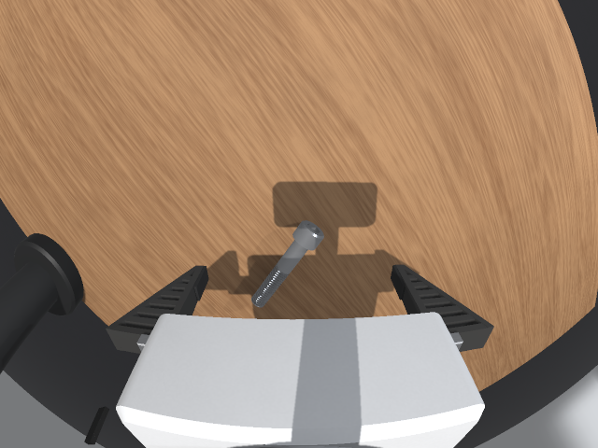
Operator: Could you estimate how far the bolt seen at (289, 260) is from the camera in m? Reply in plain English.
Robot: 0.198 metres.
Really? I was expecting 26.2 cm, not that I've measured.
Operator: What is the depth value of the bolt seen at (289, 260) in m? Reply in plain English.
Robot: Maybe 0.198 metres.
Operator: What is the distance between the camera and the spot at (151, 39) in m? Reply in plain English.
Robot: Roughly 0.146 metres.
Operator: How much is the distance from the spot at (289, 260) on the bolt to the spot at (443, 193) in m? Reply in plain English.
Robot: I'd say 0.122 metres.
